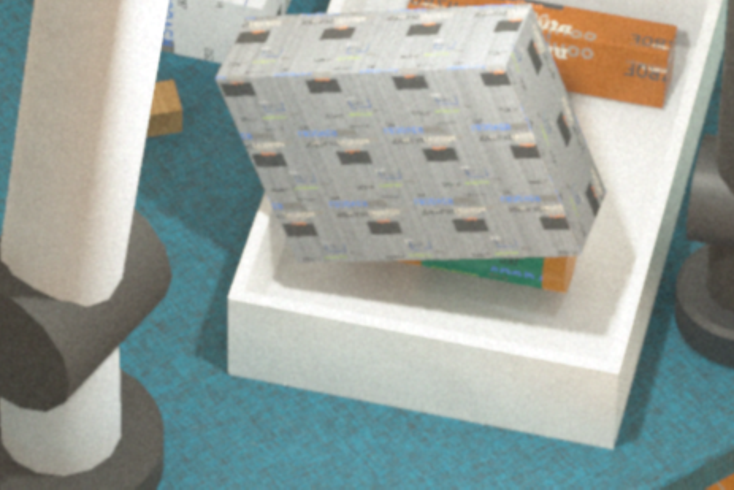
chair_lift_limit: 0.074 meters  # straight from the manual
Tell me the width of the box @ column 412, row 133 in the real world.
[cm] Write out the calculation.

Depth ≈ 376.1 cm
Edges: (244, 144), (580, 128)
Size in pixels = √((580 - 244)² + (144 - 128)²) = 336 px
Focal length ≈ 5770 px
Real size = depth × size in pixels / focal length = 376.1 × 336 / 5770 = 21.9 cm
